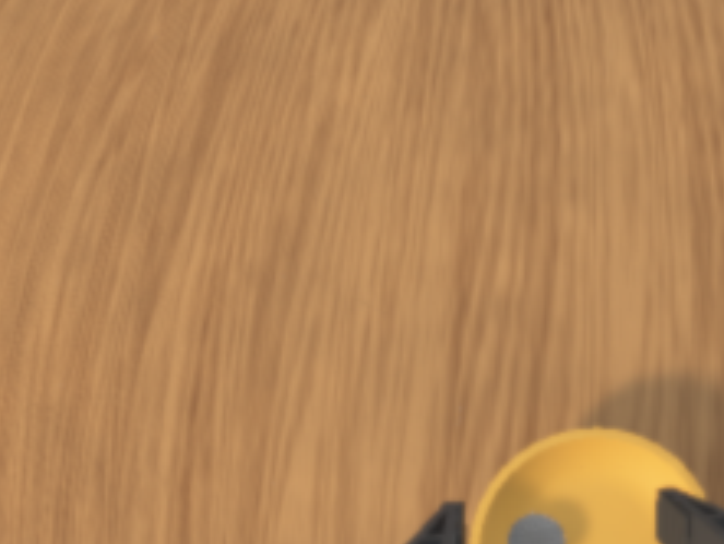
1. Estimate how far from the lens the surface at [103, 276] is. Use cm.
30.8
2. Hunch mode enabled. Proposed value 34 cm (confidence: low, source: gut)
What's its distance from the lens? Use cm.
30.8
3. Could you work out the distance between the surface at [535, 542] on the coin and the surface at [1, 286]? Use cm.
32.8
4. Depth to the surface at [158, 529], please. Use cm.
24.9
